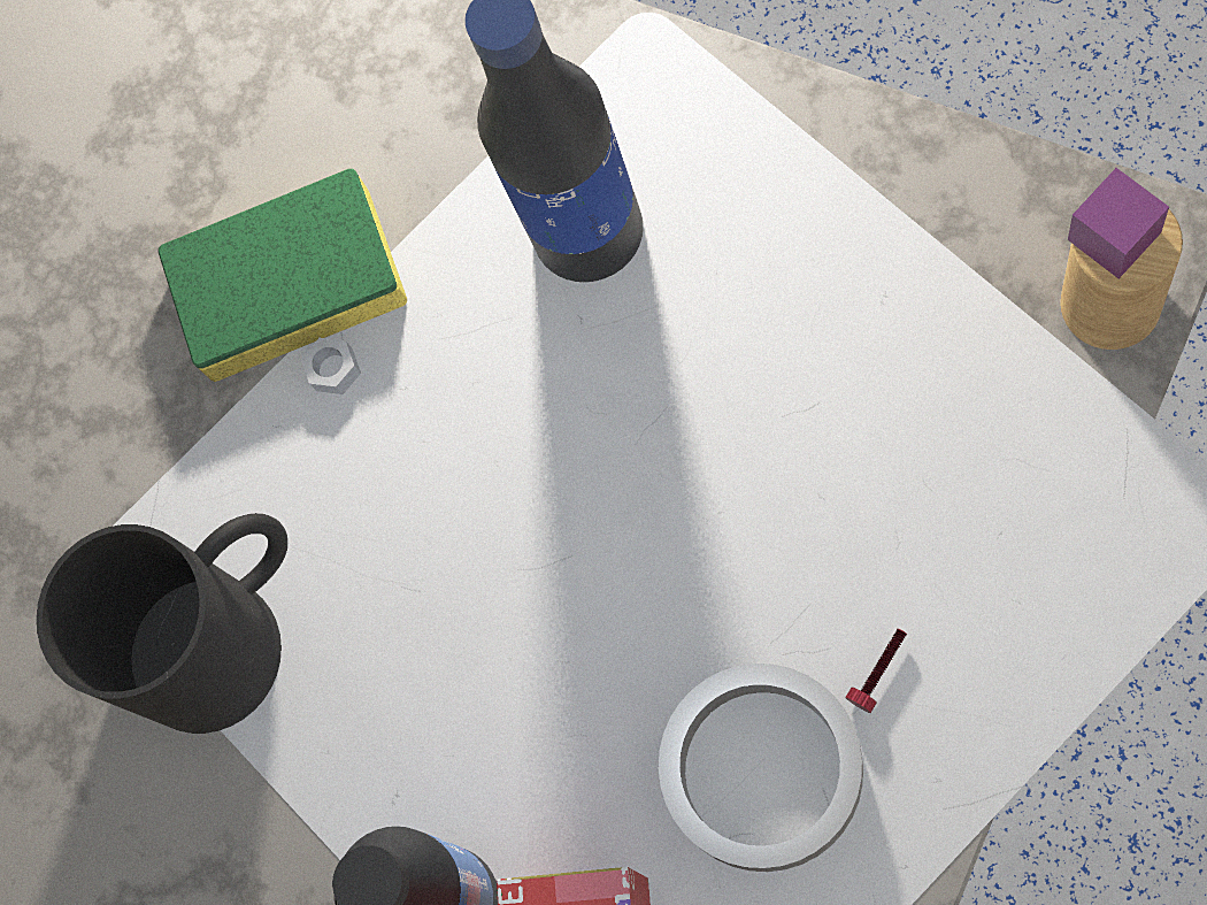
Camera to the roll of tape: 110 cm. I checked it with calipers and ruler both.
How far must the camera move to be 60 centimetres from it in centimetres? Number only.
50
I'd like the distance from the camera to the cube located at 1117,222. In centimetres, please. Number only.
103.3
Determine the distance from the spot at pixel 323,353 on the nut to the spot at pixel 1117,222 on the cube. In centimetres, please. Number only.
48.6
